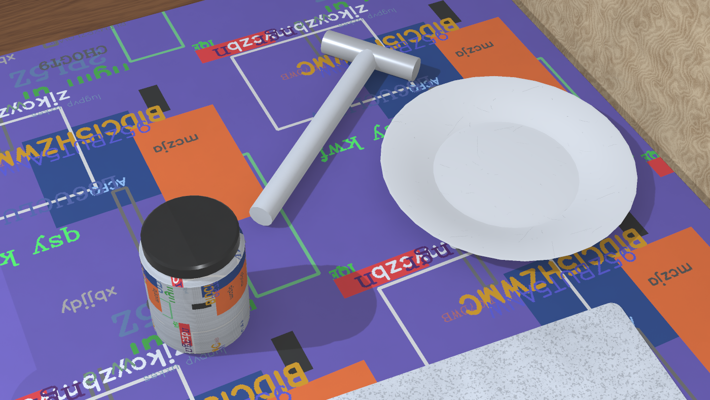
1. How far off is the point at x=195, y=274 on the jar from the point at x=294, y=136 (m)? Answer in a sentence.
That's roughly 0.302 meters.
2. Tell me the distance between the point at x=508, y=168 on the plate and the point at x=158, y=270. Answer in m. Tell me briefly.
About 0.402 meters.
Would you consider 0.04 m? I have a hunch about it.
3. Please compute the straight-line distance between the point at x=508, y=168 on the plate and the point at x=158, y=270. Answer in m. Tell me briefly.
About 0.402 meters apart.
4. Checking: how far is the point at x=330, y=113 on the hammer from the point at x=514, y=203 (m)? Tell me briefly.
Roughly 0.212 meters in a straight line.
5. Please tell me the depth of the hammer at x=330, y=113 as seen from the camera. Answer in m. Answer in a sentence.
I'd say 1.104 meters.
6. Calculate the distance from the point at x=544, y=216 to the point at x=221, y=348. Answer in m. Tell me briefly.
About 0.344 meters.
